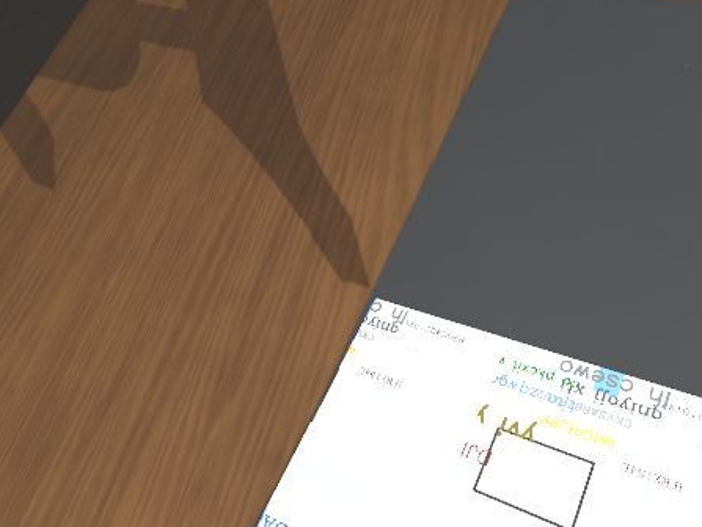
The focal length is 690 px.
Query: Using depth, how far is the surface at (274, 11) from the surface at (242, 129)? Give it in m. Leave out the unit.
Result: 0.09
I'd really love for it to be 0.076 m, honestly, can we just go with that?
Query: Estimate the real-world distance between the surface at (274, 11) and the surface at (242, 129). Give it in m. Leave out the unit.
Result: 0.09
